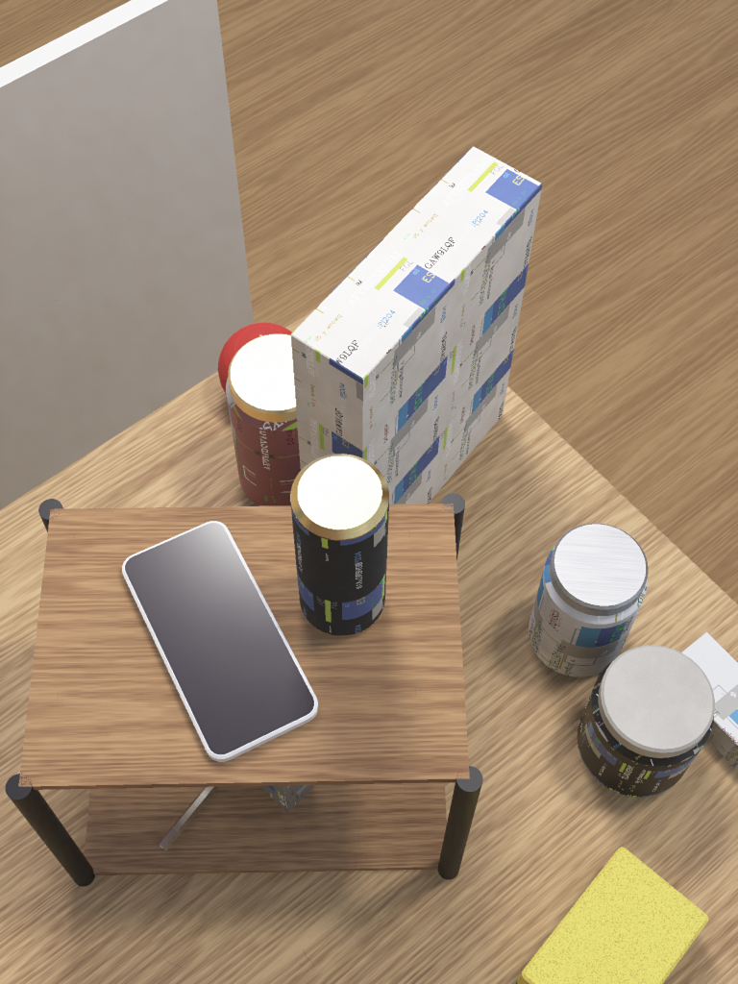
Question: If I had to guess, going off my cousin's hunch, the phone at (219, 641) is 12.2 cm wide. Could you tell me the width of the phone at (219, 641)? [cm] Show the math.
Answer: Distance from the camera ~ 79.5 cm
Edges: (165, 665), (271, 613)
Apparent size = sqrt((271 - 165)**2 + (665 - 613)**2) = 118 px
Focal length ~ 1320 px
Actual size = distance from the camera * apparent size / focal length = 79.5 * 118 / 1320 = 7.1 cm
